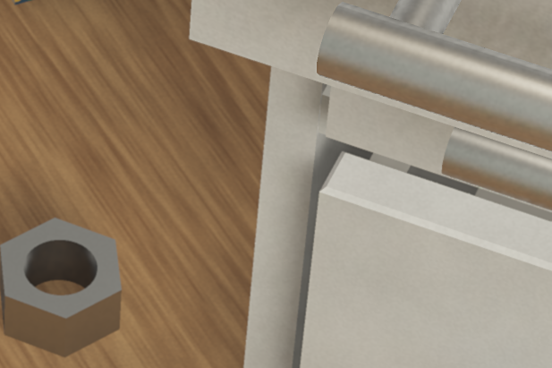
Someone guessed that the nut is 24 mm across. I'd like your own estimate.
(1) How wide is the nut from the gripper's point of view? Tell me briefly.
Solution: About 26 mm.
